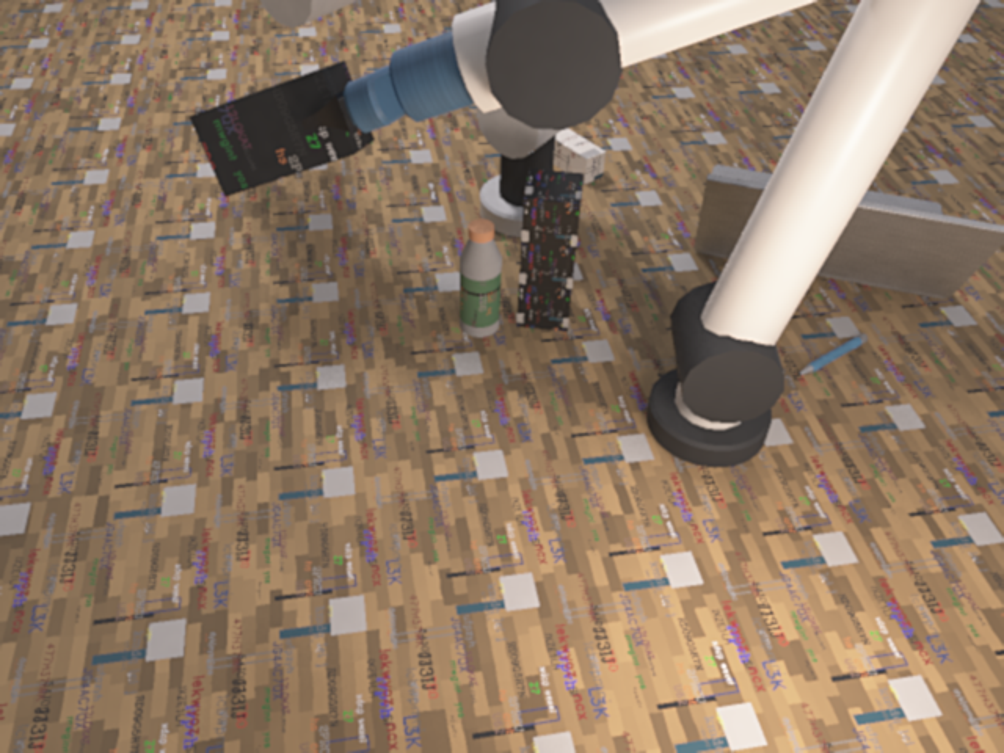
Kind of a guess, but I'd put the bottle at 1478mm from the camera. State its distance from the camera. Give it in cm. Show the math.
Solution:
Real size ~ 4.8 cm
Edge pixels: (460, 278), (501, 278)
Size in the image = 501 - 460 = 41 px
Focal length ~ 930 px
Distance = focal length * real size / size in the image = 930 * 4.8 / 41 = 108.9 cm
